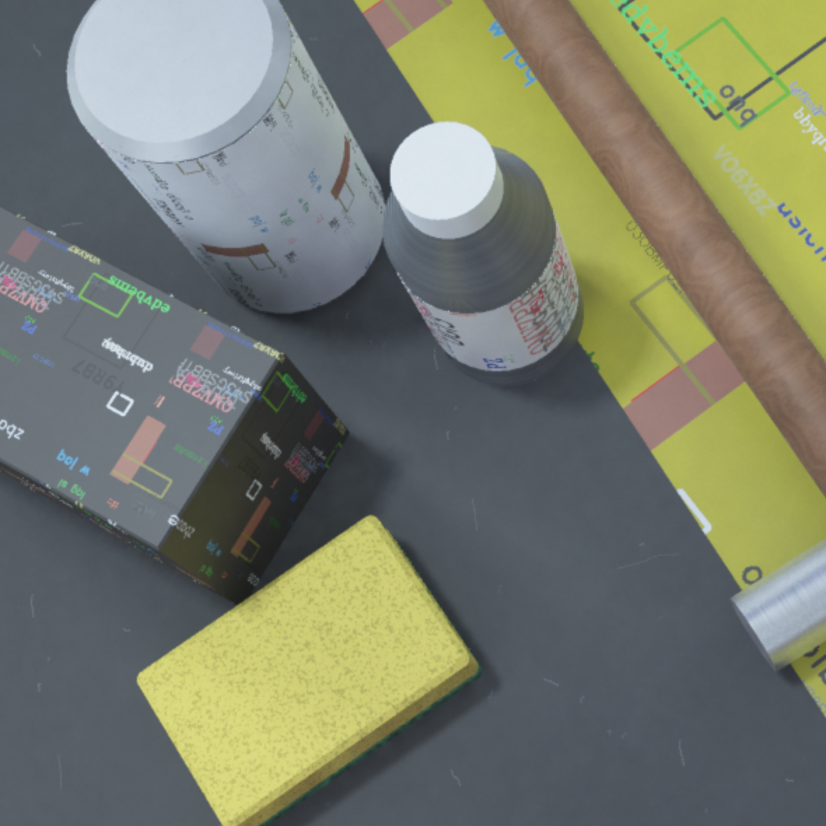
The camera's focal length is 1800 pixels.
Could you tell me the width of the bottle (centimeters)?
5
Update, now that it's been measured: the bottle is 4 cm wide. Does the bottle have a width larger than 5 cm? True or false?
false
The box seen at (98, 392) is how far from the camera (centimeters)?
44
